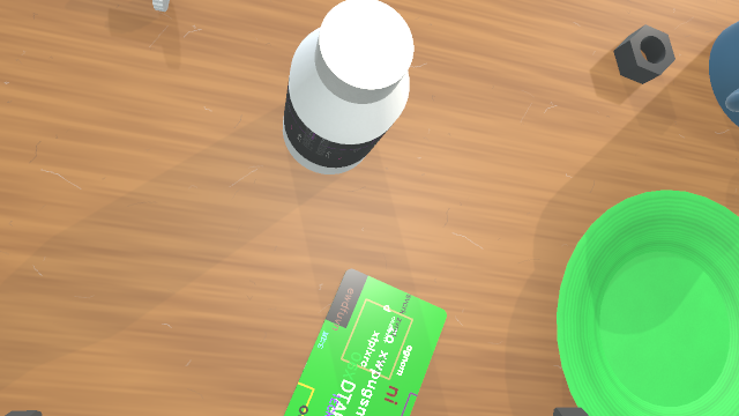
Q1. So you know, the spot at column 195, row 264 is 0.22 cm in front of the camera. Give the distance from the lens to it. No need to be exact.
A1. That 0.22 cm doesn't fit this picture. I'd estimate 0.22 m.

